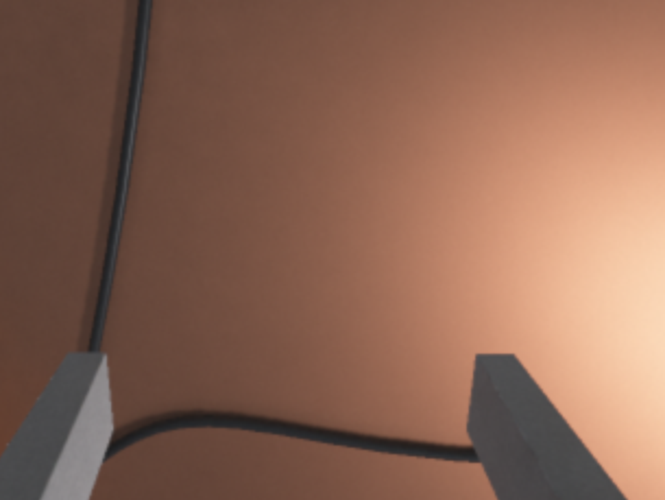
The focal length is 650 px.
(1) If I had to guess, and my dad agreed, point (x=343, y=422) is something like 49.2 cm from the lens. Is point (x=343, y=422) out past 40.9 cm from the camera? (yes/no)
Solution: No.
